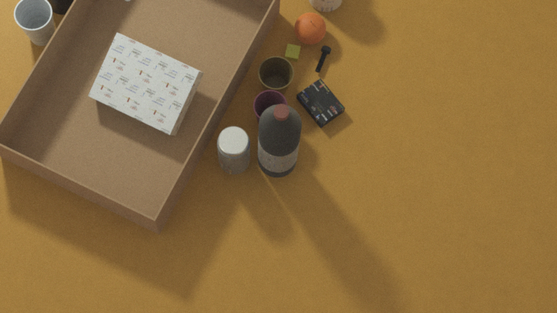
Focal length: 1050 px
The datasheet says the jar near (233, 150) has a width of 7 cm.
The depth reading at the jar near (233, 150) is 226 cm.
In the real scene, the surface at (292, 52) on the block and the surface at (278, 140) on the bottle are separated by 38 cm, point to point.
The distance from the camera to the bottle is 216 cm.
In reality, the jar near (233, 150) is 7 cm wide.
